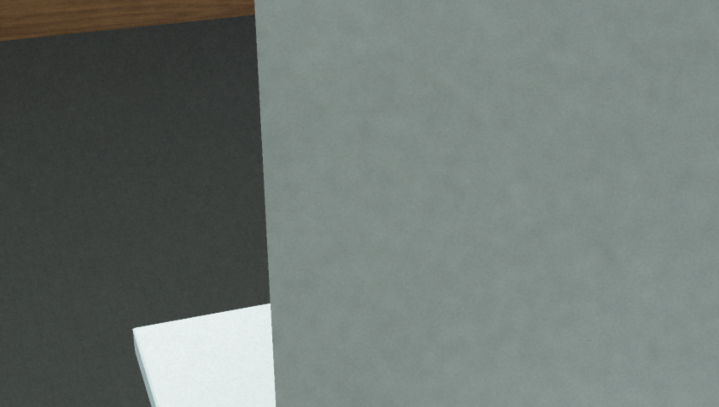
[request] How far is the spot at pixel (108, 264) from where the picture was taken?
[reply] 296 centimetres
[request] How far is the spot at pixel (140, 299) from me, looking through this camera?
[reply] 283.6 centimetres
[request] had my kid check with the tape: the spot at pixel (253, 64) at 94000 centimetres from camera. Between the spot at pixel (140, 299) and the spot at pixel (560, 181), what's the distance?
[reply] 221.3 centimetres
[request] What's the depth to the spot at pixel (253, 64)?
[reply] 94000 centimetres can't be right. It looks like about 392.9 centimetres.
